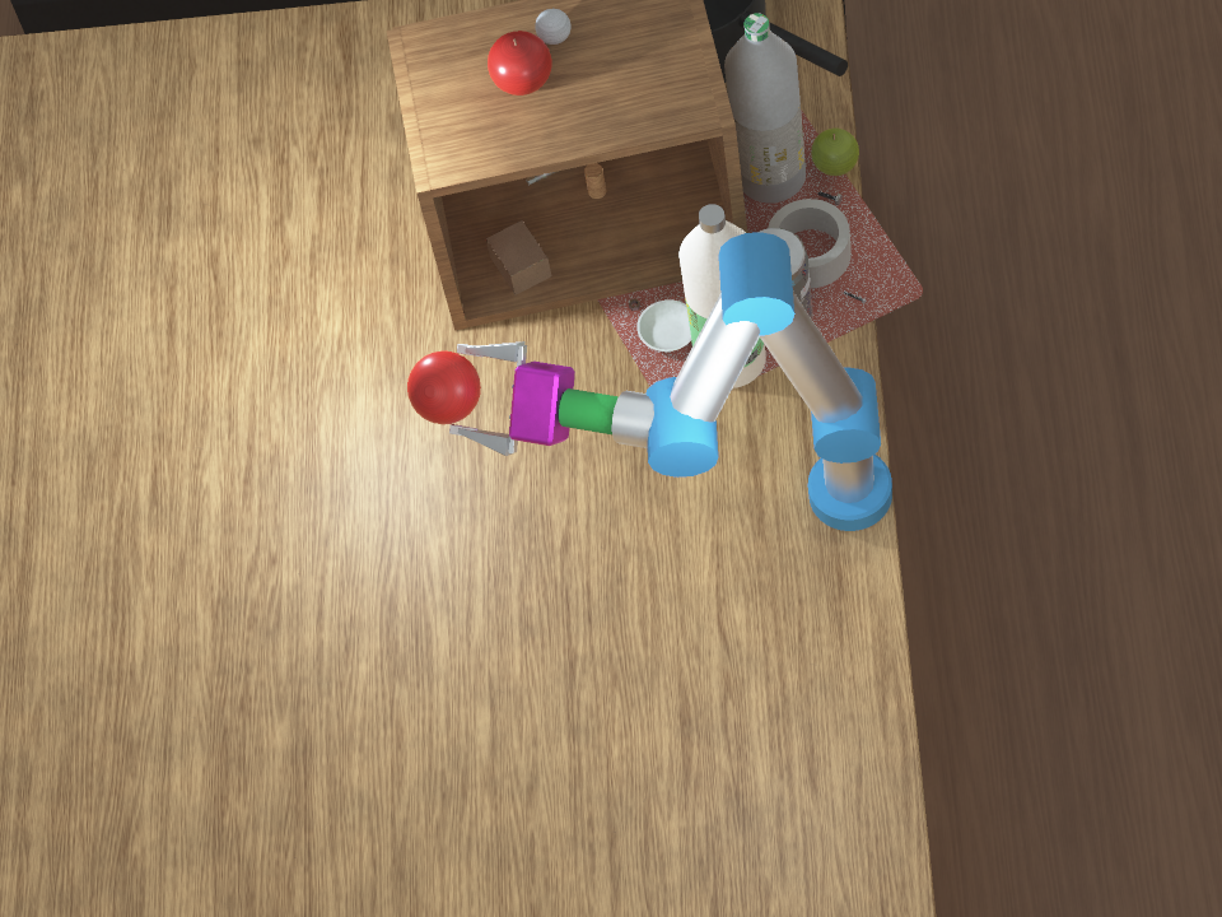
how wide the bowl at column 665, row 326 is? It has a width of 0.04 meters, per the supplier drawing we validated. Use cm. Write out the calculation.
Actual span ≈ 4.0 cm (your figure)
No estimate is needed, so the answer is 4.0 cm.
